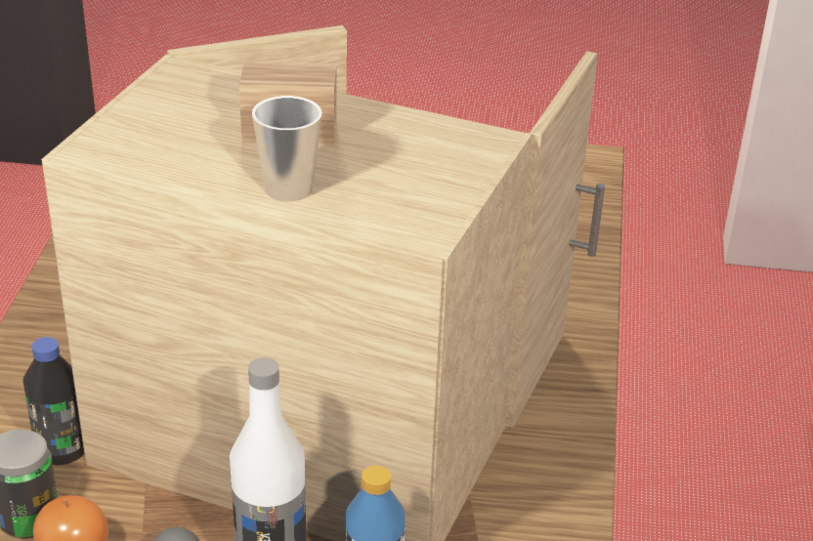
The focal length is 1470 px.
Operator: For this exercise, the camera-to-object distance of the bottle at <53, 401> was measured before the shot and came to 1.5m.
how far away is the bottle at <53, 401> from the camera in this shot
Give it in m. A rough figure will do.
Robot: 1.5m
